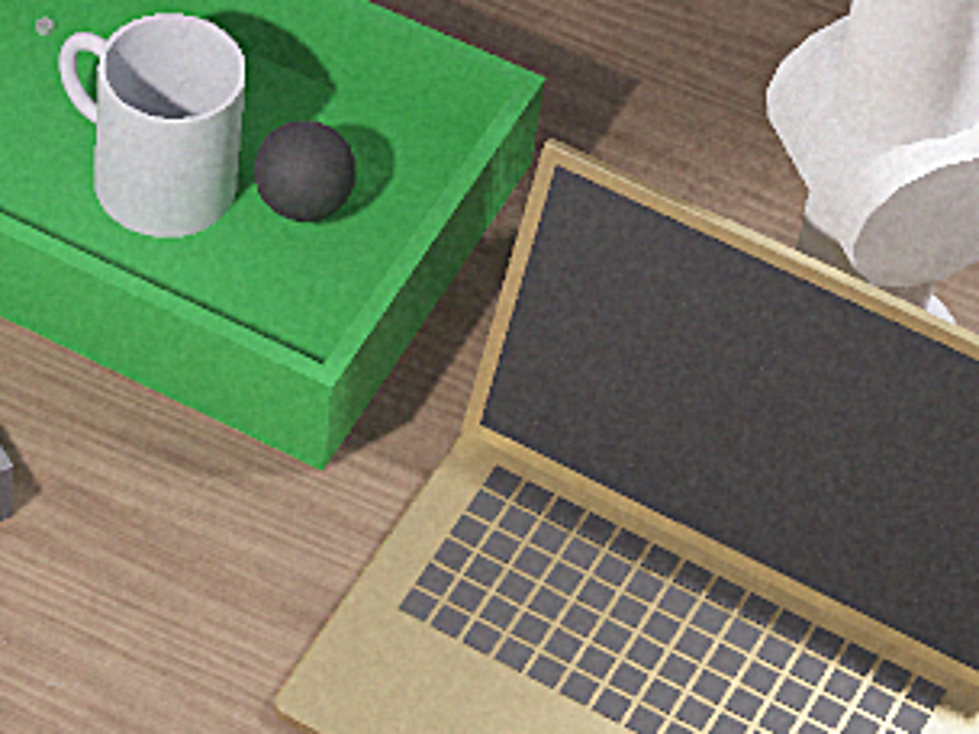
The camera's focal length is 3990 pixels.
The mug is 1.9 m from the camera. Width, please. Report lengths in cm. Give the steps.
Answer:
Distance ≈ 190.0 cm (given)
Edge pixels: (99, 141), (240, 109)
Apparent size = sqrt((240 - 99)^2 + (141 - 109)^2) = 145 px
Actual size = distance * apparent size / focal length = 190.0 * 145 / 3990 = 6.9 cm
